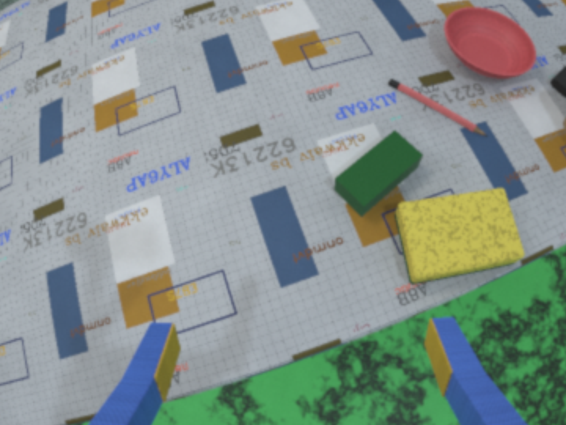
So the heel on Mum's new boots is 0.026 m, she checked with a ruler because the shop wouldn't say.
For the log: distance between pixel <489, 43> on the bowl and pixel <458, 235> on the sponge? 0.268 m
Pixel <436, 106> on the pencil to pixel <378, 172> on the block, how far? 0.112 m
